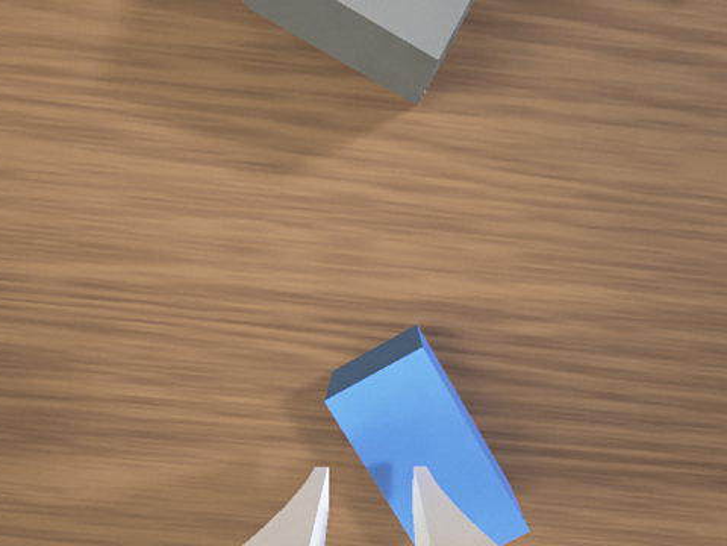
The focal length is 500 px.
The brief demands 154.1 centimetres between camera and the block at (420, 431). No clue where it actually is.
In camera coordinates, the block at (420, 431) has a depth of 12.7 centimetres.
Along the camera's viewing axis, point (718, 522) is 15.1 centimetres out.
